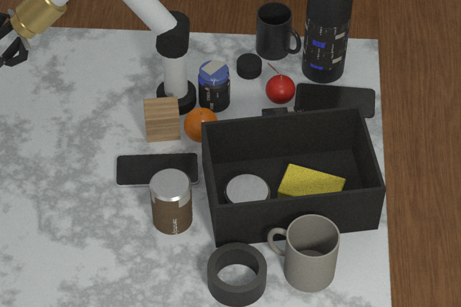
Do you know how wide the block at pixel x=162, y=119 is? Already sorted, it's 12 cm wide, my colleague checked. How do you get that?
Actual span: about 12.0 cm (your figure)
Answer: 12.0 cm
